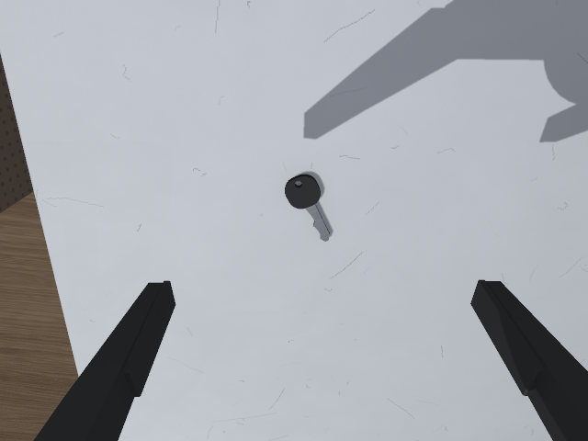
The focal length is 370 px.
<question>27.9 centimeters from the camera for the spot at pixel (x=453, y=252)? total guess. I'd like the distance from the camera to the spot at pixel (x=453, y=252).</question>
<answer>Roughly 22 centimeters.</answer>
